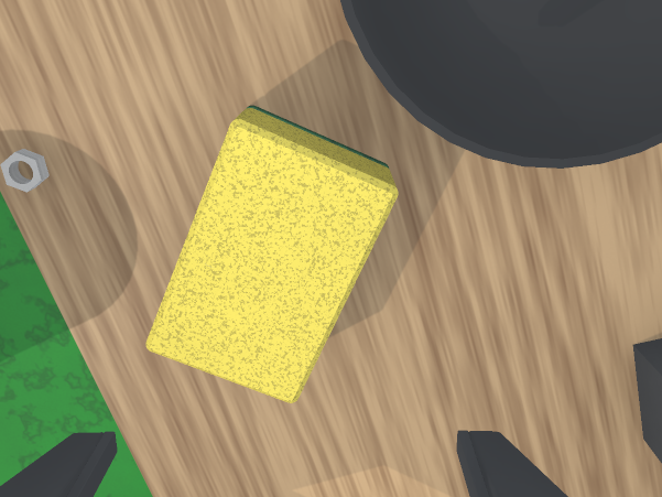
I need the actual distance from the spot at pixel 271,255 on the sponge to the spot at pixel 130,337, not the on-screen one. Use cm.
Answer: 8.7 centimeters
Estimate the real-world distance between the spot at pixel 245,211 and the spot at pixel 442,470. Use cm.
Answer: 15.4 centimeters
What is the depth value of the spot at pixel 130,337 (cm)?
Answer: 25 centimeters
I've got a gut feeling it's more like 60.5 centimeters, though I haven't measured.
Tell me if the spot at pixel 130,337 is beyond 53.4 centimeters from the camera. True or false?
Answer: False
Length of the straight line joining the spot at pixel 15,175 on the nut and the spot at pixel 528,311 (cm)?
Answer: 20.1 centimeters
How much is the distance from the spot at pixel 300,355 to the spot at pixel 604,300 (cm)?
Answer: 12.4 centimeters
